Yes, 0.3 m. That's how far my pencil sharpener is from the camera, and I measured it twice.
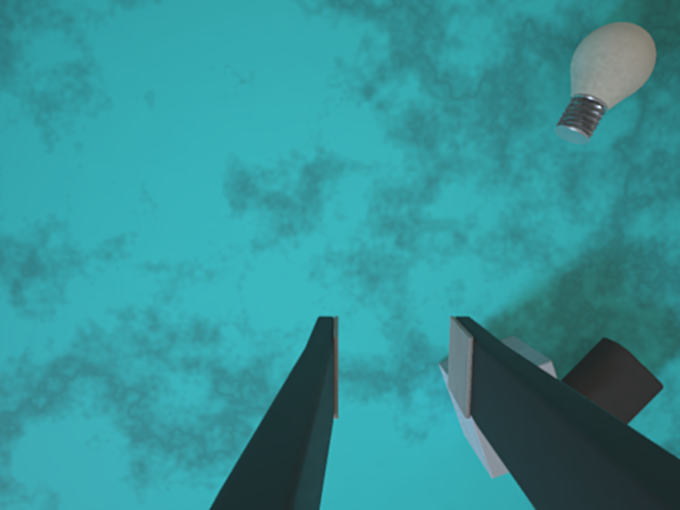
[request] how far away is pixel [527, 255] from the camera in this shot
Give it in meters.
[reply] 0.236 m
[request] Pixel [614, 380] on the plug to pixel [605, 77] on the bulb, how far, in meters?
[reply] 0.143 m
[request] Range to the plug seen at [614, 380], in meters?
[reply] 0.223 m
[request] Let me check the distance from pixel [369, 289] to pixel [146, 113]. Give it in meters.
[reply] 0.141 m
